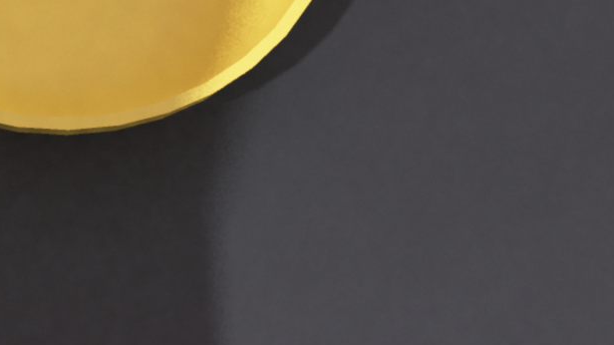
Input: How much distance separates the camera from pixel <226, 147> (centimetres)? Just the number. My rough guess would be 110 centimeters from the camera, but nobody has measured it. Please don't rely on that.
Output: 75.7
